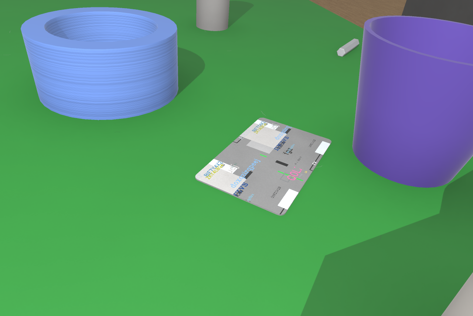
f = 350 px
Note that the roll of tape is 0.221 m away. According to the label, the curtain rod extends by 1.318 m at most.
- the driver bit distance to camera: 0.395 m
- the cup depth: 0.174 m
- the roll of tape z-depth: 0.221 m
